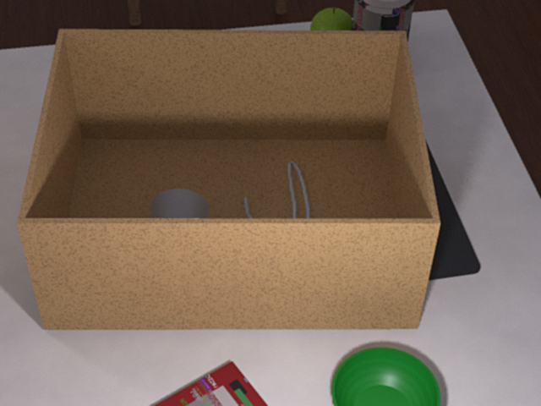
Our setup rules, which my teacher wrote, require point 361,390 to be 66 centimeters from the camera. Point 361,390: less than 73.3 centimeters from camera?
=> No
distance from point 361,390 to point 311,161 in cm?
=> 33.3 centimeters or so.
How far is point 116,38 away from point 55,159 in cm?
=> Straight line: 16.3 centimeters.
